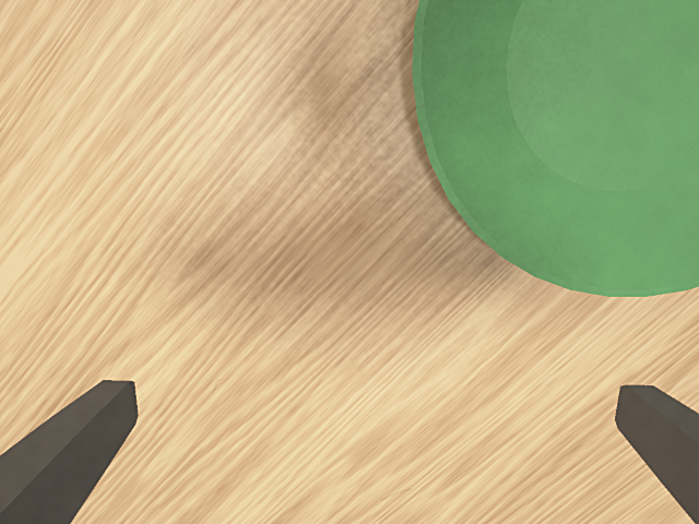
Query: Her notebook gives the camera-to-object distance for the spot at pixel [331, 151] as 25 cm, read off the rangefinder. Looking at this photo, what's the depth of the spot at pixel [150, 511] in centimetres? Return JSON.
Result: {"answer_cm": 31.5}
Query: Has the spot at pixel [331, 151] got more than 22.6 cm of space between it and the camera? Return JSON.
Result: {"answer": true}
